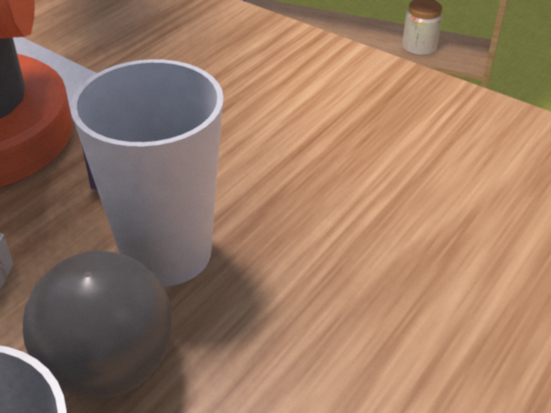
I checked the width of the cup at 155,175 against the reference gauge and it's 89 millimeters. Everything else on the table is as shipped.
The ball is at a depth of 451 millimeters.
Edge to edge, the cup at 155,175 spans 89 millimeters.
